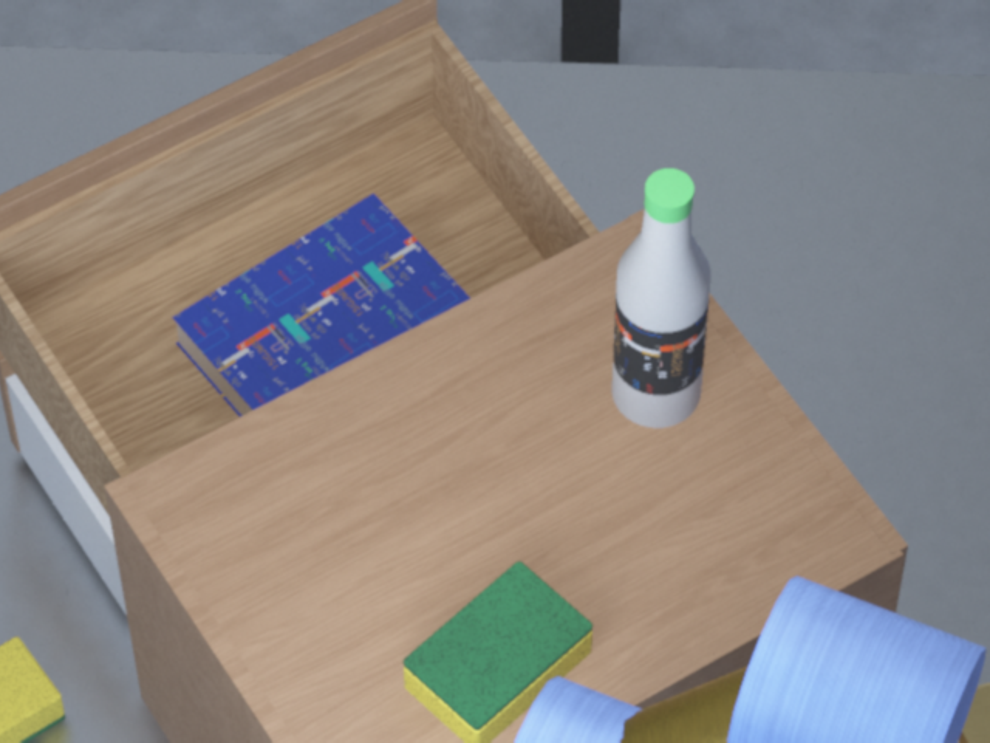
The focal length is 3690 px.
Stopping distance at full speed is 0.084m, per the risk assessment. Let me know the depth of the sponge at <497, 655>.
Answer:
Depth: 2.32m.
